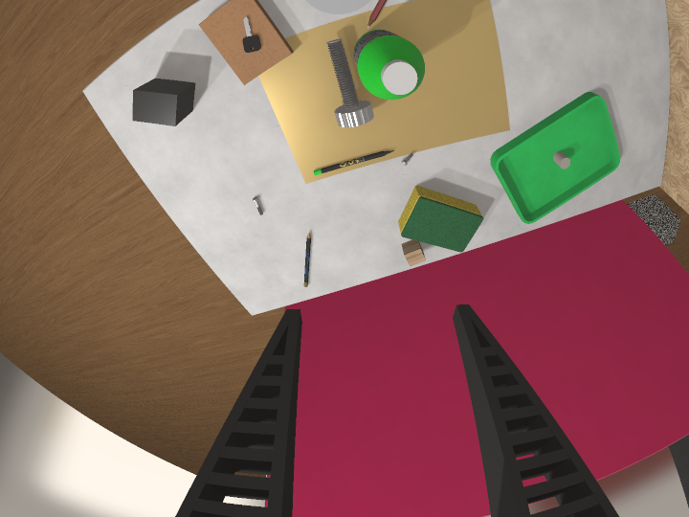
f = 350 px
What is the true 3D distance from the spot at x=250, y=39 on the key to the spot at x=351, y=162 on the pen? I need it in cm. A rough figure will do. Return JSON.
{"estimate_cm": 22}

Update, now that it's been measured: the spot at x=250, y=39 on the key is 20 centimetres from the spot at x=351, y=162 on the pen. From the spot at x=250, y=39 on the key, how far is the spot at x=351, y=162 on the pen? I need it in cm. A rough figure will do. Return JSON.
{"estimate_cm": 20}

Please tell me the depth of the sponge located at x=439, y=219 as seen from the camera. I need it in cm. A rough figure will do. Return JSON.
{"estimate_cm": 47}

